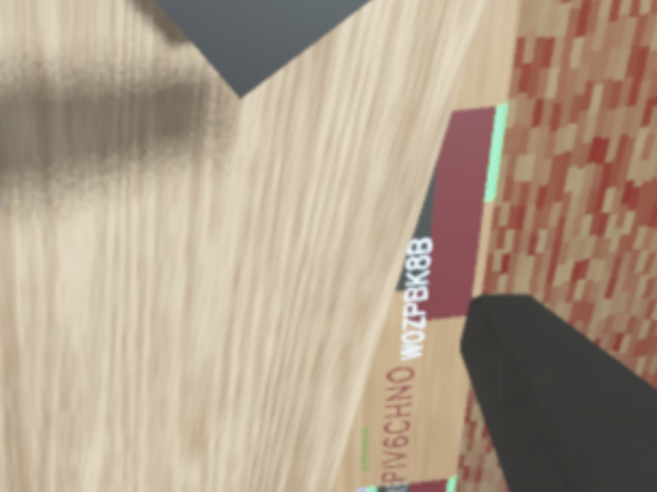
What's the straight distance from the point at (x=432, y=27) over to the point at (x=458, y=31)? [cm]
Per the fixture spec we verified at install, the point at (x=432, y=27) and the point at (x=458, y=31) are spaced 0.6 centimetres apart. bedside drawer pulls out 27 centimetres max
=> 0.6 centimetres
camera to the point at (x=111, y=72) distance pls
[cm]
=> around 16.1 centimetres
